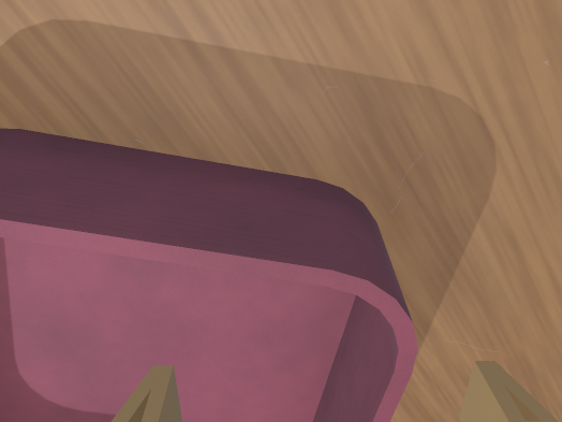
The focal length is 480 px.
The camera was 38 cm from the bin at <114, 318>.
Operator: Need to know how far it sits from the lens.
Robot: 38 cm.
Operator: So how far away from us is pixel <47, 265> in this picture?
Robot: 35.4 cm.
